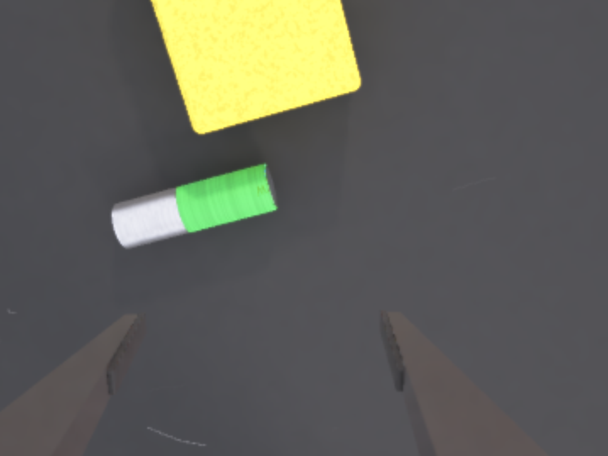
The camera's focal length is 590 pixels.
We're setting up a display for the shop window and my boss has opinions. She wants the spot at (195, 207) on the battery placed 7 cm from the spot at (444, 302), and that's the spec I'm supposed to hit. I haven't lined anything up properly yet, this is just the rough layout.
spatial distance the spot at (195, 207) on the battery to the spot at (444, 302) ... 13 cm
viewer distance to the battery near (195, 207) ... 25 cm
